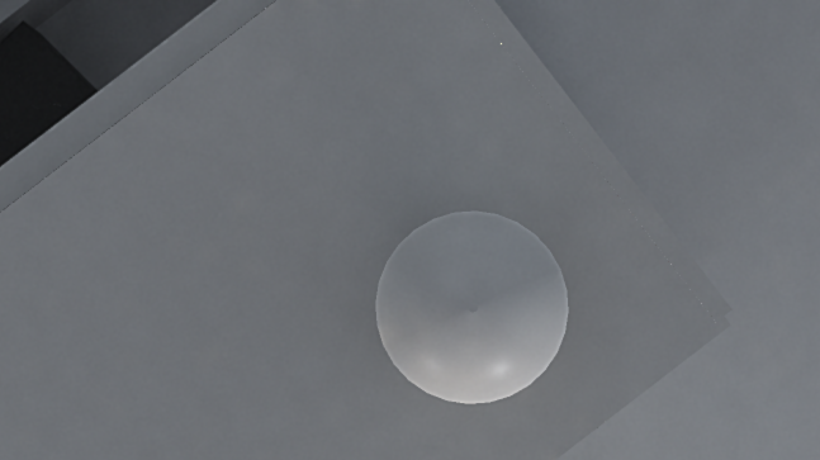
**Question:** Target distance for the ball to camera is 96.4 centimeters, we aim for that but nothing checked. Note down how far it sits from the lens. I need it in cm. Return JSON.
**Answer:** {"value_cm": 97.1}

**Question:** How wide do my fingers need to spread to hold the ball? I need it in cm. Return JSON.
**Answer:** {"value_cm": 5.5}

